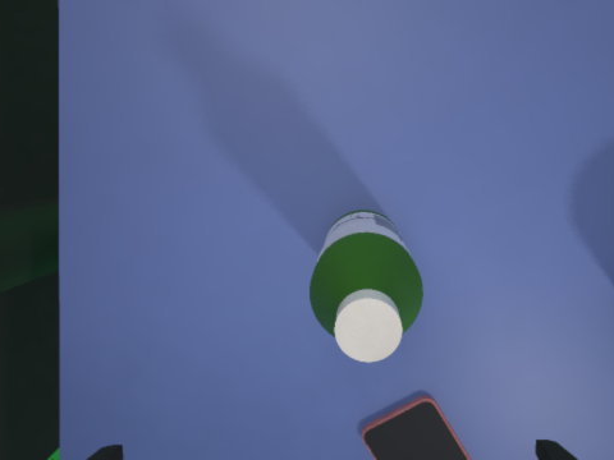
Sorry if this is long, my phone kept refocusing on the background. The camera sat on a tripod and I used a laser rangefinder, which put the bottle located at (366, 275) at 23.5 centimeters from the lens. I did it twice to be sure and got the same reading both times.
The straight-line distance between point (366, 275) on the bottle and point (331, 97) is 19.7 centimeters.
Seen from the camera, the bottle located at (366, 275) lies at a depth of 23.5 centimeters.
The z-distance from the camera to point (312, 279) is 26.6 centimeters.
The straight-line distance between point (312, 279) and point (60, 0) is 33 centimeters.
